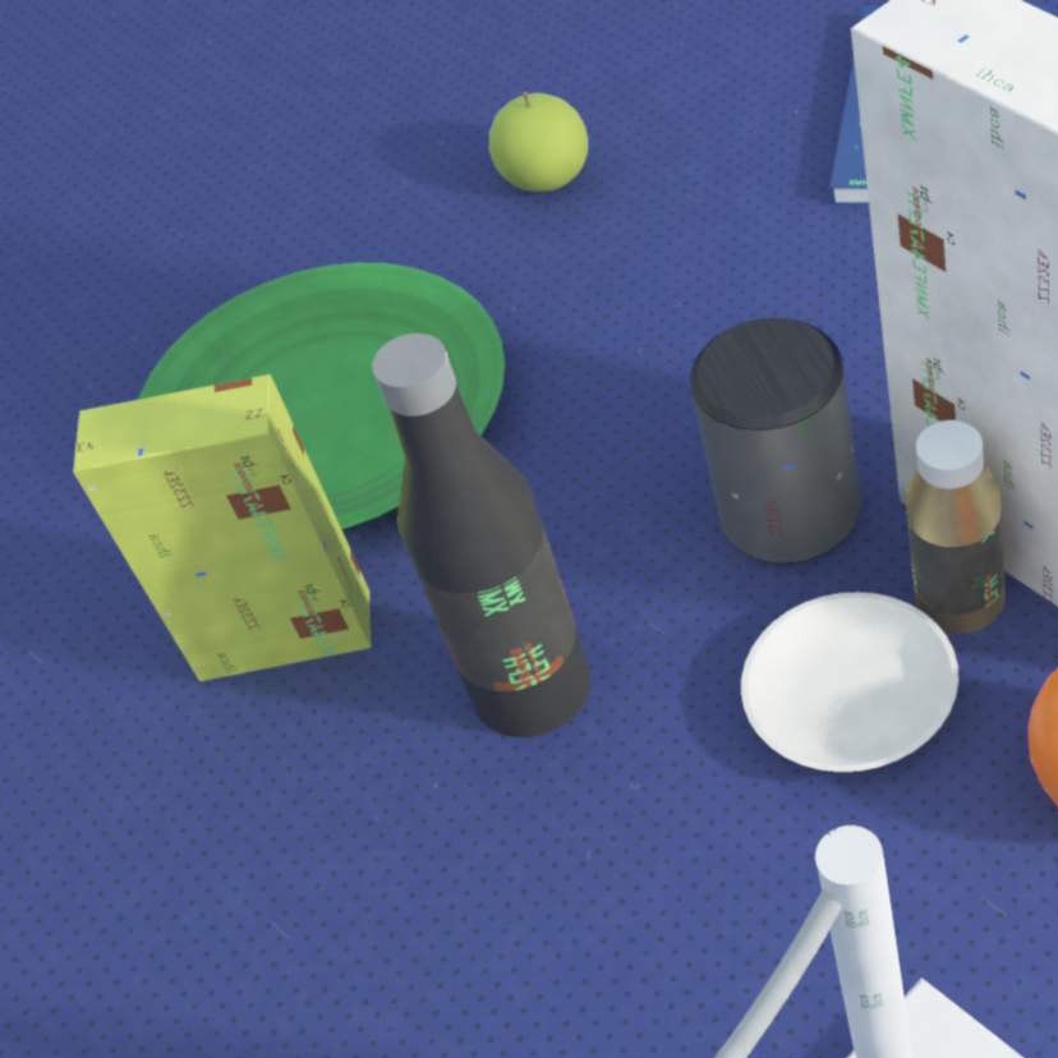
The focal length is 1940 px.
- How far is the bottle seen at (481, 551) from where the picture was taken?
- It's about 833 mm away.
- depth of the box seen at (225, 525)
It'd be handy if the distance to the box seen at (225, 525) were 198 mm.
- 899 mm, roughly.
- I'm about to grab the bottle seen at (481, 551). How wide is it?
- Around 58 mm, I'd say.
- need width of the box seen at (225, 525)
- 95 mm
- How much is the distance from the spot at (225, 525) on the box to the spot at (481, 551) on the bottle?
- It's about 146 mm.
